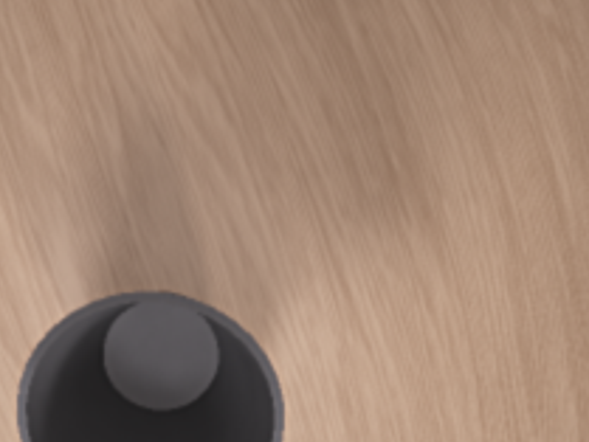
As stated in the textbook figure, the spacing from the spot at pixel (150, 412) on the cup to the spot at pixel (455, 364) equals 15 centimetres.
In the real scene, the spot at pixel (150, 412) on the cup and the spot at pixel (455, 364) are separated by 15 centimetres, point to point.
